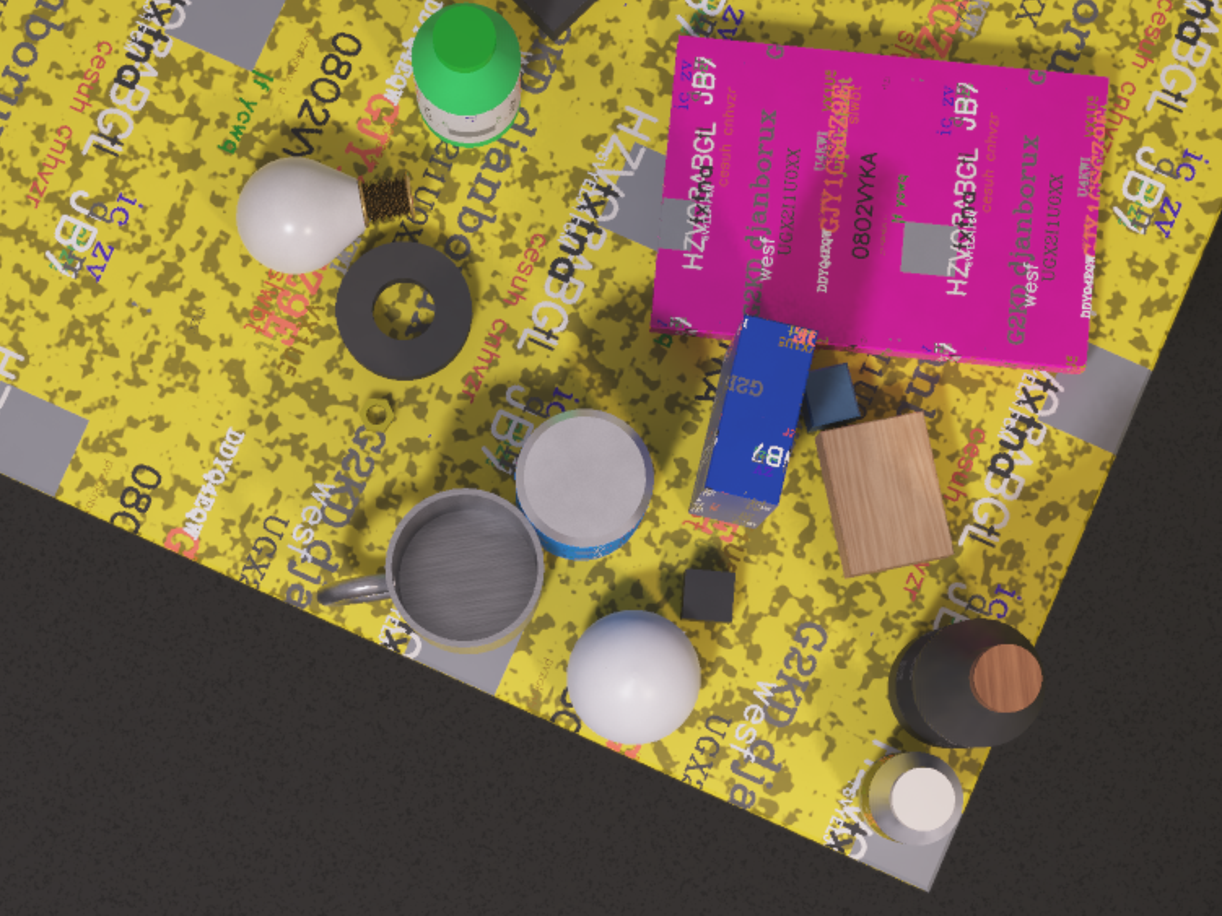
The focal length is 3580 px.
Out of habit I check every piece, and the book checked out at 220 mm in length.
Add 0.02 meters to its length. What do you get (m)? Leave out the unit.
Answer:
0.24
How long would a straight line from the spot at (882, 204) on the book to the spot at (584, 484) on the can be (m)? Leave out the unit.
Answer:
0.24
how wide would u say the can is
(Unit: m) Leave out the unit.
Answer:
0.07
